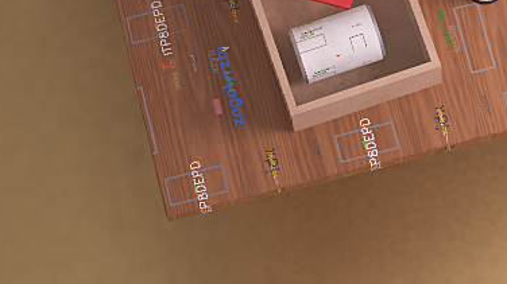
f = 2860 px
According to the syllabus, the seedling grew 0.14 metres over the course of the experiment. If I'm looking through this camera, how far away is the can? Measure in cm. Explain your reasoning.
Real span ≈ 11.0 cm
Edge pixels: (296, 57), (378, 30)
Span in pixels = √((378 − 296)² + (57 − 30)²) = 86 px
Distance from the camera = focal length × real span / span in pixels = 2860 × 11.0 / 86 = 365.8 cm
